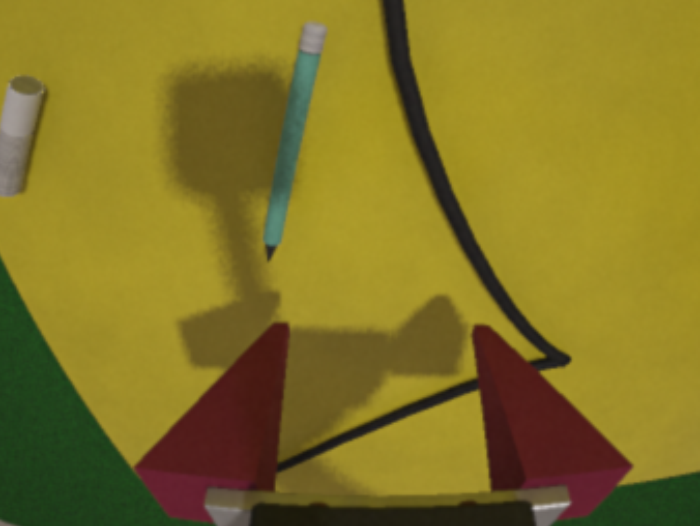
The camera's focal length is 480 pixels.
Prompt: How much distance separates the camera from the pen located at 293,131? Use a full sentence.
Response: Along the camera's viewing axis, the pen located at 293,131 is 148mm out.

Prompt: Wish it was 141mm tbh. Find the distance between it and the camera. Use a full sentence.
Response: The scene depth at the pen located at 293,131 is 148mm.

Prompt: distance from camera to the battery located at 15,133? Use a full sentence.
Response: Relative to the camera, the battery located at 15,133 sits at a depth of 141mm.

